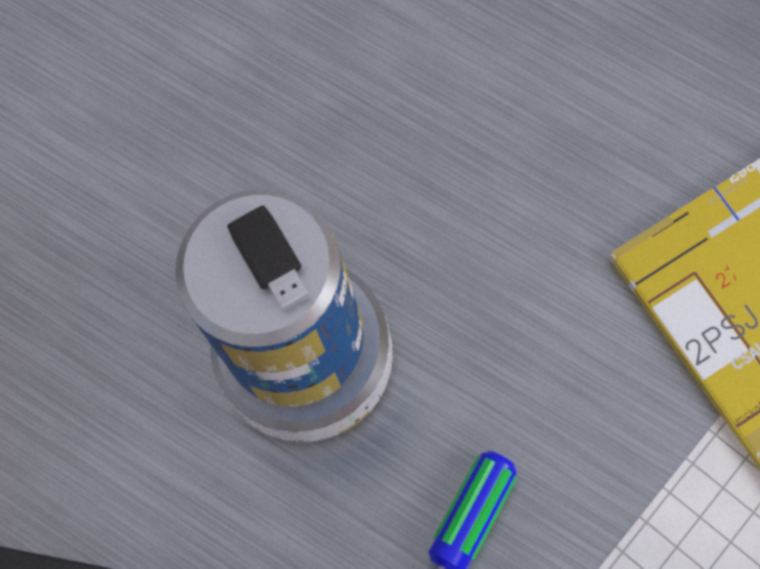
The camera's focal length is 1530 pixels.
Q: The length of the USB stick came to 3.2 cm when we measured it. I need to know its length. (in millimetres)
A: 32 millimeters.
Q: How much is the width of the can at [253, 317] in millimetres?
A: 47 millimeters.
